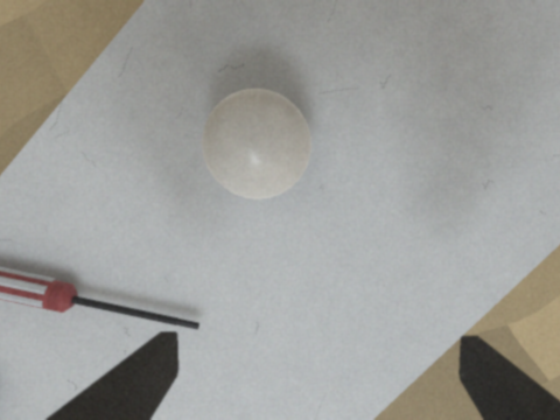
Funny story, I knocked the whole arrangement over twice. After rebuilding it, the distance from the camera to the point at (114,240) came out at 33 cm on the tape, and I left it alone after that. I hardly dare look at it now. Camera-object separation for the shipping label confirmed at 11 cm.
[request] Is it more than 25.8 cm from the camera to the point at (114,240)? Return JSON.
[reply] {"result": true}
